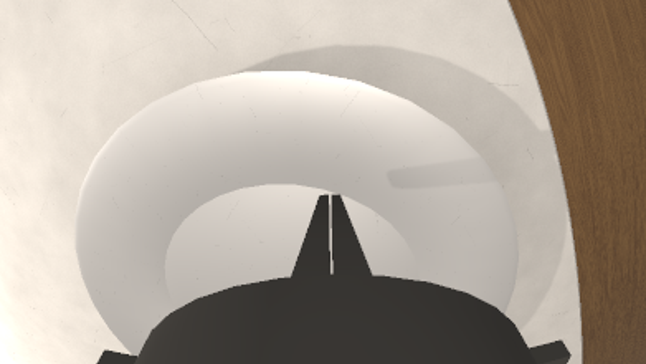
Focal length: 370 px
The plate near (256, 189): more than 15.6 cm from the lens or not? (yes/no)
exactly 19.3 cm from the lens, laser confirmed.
Yes
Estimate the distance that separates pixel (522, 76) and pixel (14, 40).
30.2 cm
